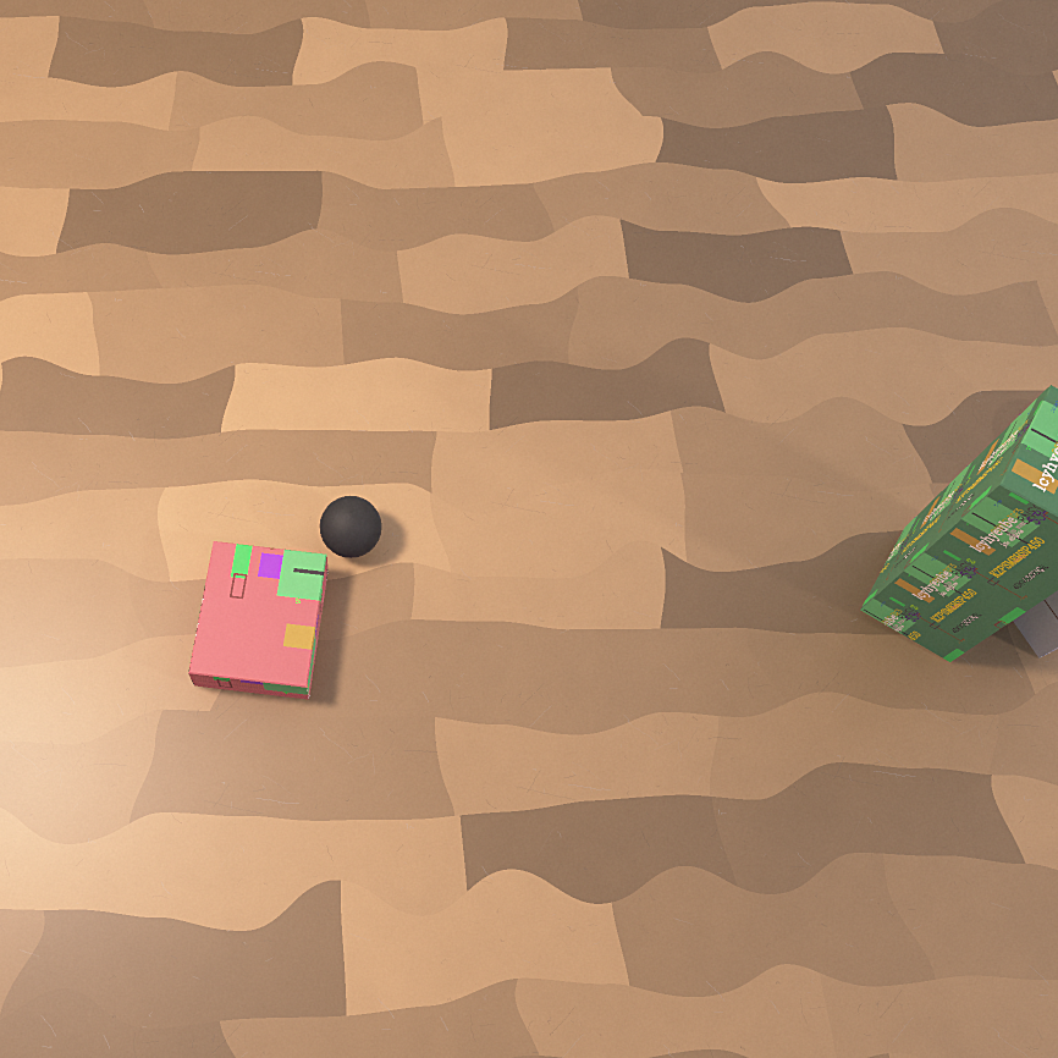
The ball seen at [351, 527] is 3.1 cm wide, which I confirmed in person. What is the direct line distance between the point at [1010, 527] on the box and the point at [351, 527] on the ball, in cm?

About 30.6 cm.

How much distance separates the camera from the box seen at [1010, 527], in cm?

About 53.3 cm.

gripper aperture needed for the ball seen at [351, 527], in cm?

3.1 cm.

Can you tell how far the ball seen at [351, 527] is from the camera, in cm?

About 64 cm.

